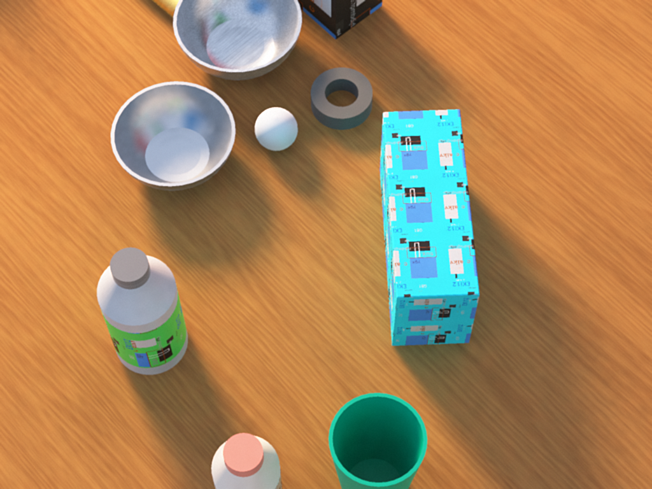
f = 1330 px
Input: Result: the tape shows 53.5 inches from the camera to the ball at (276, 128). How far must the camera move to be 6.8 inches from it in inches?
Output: 46.7
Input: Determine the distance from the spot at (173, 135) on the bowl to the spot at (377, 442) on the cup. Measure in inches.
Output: 16.1
